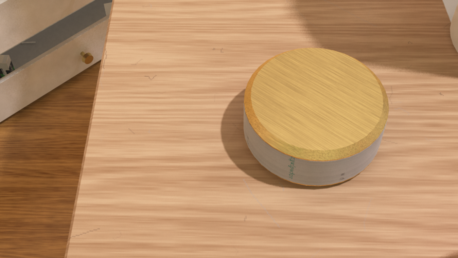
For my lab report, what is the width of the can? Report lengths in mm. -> Roughly 82 mm.
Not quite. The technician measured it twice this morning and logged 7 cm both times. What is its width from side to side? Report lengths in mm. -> 70 mm.
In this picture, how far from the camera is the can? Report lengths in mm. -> Roughly 319 mm.
